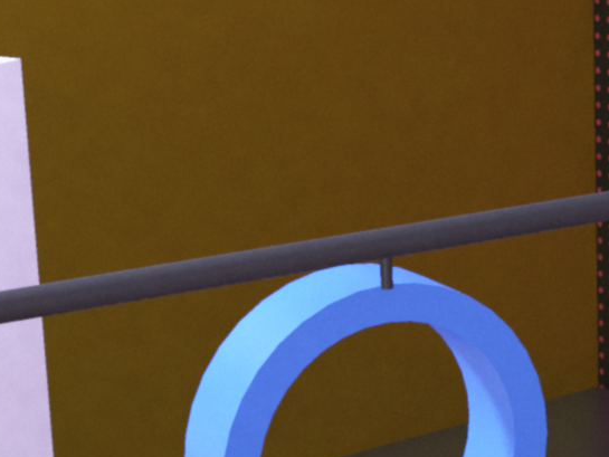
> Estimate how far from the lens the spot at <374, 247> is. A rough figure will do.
53 cm
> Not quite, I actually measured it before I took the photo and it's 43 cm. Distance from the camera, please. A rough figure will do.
43 cm
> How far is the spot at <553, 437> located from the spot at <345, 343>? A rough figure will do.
39 cm
